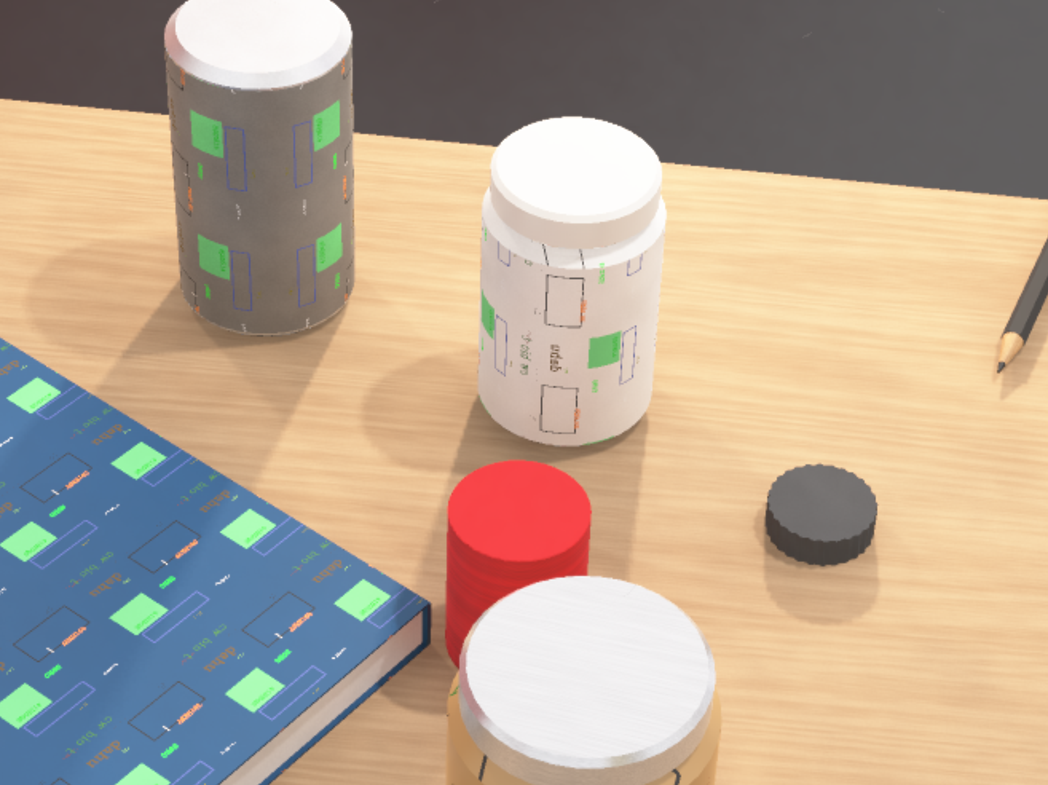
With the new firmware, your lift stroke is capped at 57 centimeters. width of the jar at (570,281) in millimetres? 63
